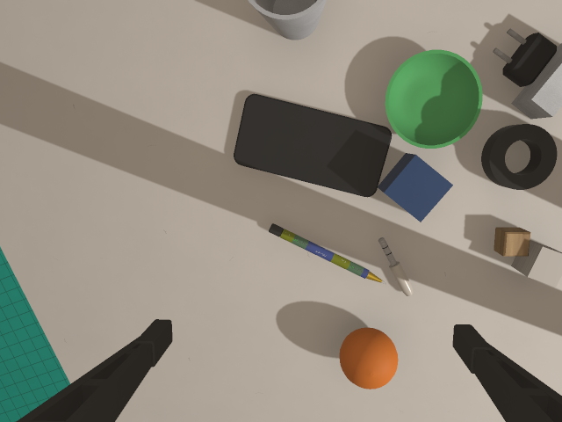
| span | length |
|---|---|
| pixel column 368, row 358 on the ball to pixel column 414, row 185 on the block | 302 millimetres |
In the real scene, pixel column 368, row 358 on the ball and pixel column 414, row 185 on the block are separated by 302 millimetres, point to point.
